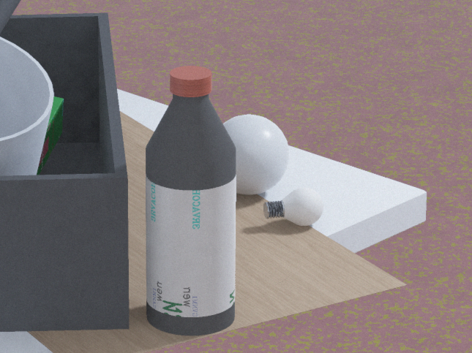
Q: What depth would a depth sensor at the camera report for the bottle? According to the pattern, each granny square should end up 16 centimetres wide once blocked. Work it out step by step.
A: True size ~ 19.9 cm
Endpoints: (190, 66), (190, 335)
Size in pixels = 335 - 66 = 269 px
Focal length ~ 2370 px
Distance = focal length * true size / size in pixels = 2370 * 19.9 / 269 = 175.3 cm
